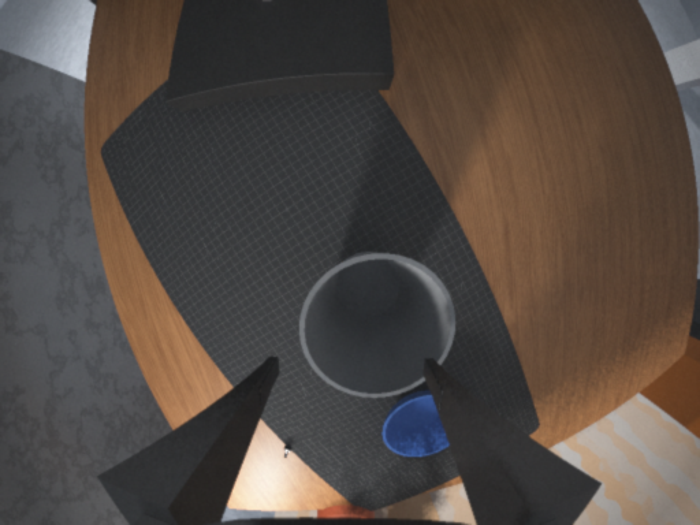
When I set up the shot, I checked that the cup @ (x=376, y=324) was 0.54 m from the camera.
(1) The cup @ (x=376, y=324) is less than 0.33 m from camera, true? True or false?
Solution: False
